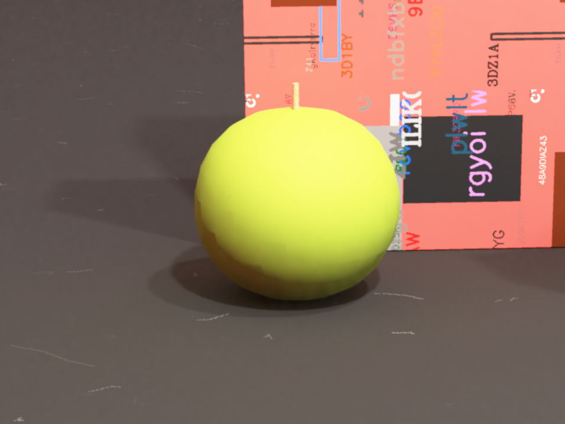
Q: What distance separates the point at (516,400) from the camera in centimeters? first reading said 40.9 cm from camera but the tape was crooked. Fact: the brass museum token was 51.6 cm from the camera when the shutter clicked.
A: The point at (516,400) sits about 47.3 cm away.
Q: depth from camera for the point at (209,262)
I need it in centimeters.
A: 63.2 cm from the camera.
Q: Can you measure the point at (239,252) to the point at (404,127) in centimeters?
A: Straight line: 11.7 cm.
